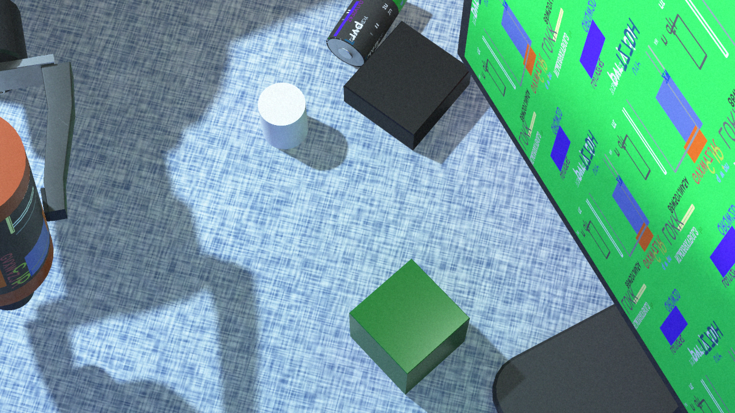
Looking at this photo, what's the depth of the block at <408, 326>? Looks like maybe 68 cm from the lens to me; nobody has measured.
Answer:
83.8 cm.
